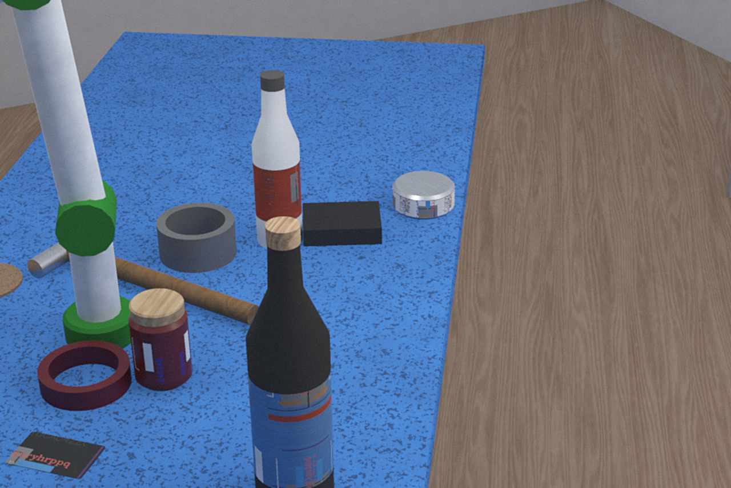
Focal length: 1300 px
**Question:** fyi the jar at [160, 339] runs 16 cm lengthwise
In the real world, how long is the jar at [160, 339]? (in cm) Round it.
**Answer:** 16 cm

